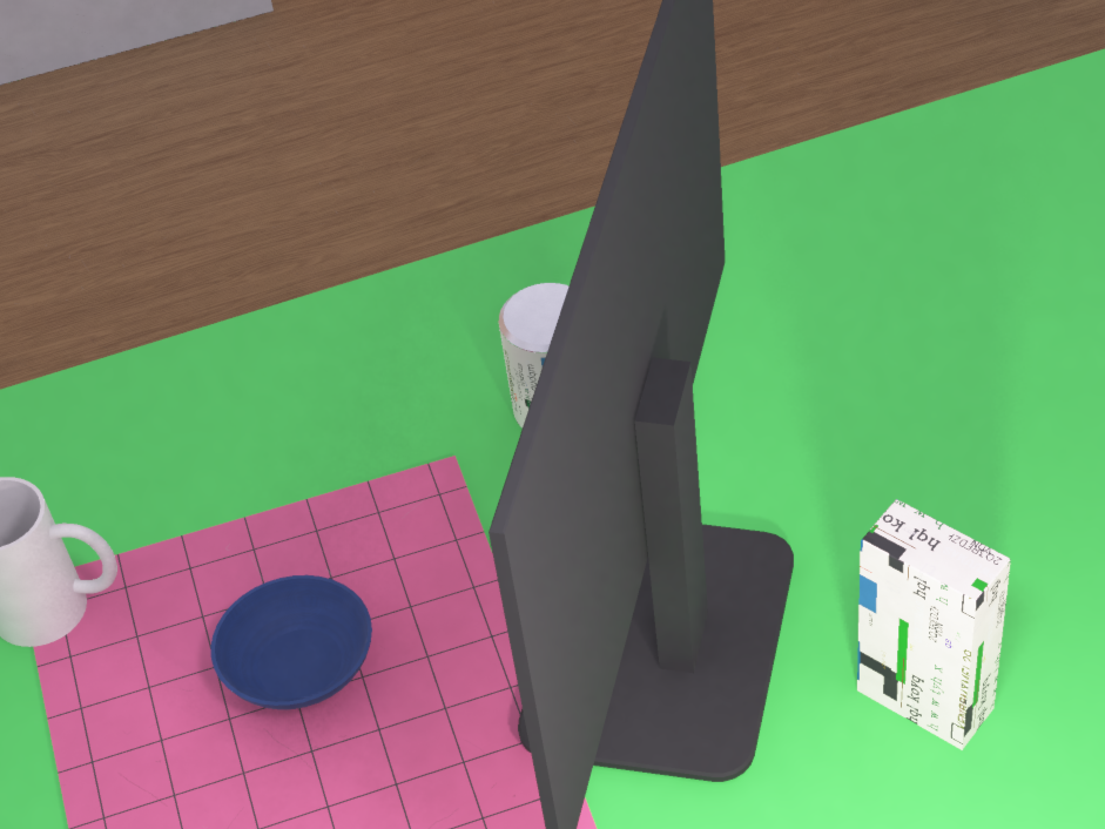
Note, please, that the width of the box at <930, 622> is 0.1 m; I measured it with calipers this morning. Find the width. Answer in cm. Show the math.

Actual size = 10.0 cm, as given
There's nothing to calculate: the width is 10.0 cm.
